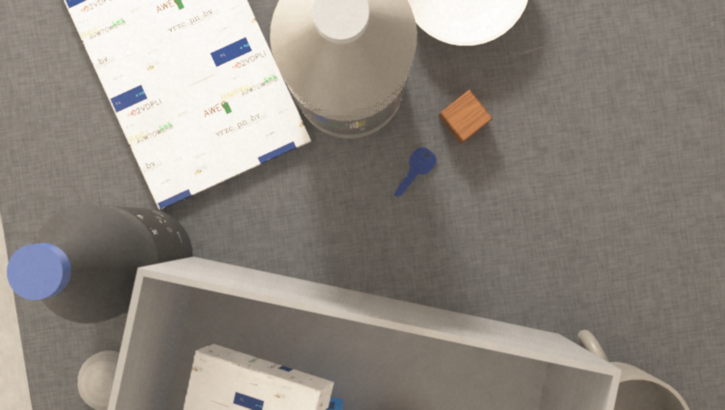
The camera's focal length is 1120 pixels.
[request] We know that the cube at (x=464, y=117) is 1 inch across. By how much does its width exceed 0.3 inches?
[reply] 0.7 inches
